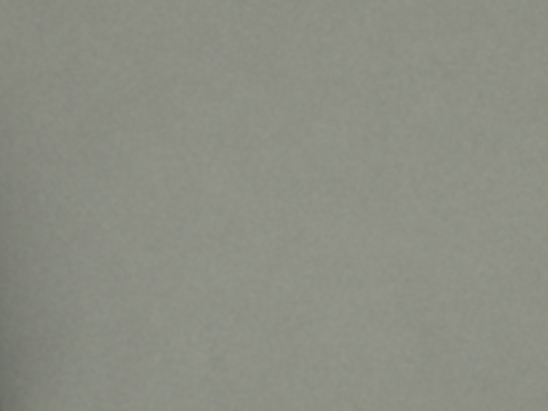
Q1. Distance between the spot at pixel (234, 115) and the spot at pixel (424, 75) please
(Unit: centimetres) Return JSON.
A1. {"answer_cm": 5.5}

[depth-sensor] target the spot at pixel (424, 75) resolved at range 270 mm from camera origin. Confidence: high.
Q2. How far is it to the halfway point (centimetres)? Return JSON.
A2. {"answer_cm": 13.5}

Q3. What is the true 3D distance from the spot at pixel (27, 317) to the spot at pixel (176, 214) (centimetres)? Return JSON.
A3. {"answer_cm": 6.4}

